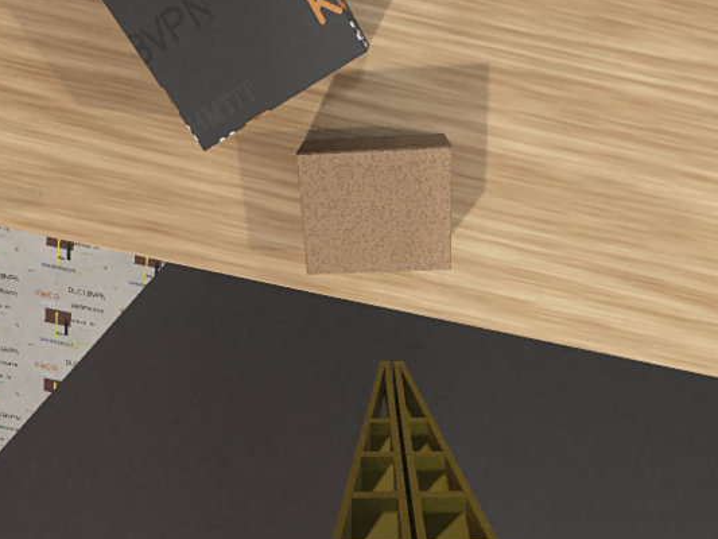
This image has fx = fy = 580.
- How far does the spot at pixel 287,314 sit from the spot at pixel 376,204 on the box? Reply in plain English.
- Just about 630 millimeters.
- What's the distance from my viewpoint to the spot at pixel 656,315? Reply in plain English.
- Somewhere near 316 millimeters.
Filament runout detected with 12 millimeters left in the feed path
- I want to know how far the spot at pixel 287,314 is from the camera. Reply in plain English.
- The camera is 873 millimeters from the spot at pixel 287,314.
